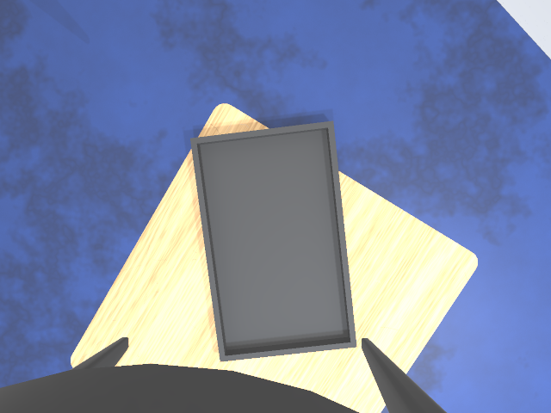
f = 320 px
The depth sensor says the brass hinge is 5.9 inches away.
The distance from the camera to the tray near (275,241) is 13.5 inches.
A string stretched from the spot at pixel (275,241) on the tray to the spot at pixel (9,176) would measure 11.4 inches.
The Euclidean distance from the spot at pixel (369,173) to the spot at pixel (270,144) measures 4.2 inches.
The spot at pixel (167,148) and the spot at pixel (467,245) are 13.1 inches apart.
